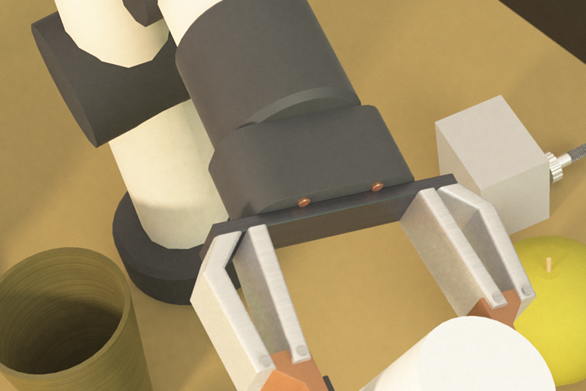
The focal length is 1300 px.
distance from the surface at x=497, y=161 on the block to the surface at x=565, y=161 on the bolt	3 inches
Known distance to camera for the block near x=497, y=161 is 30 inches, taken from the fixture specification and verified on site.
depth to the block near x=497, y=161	30 inches
